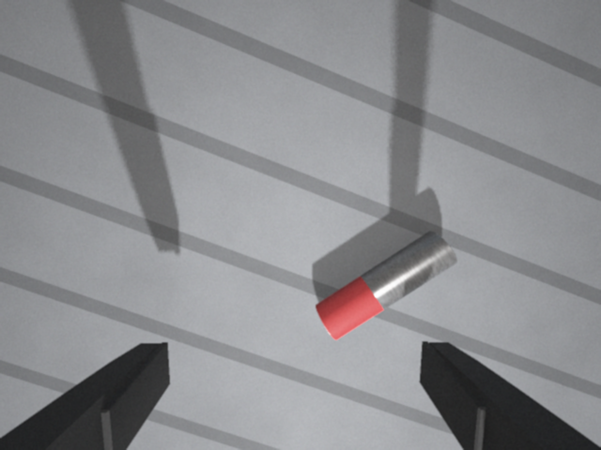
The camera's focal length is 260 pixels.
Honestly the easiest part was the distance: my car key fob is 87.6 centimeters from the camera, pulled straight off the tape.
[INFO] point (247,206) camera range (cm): 12.7
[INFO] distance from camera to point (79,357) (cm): 13.4
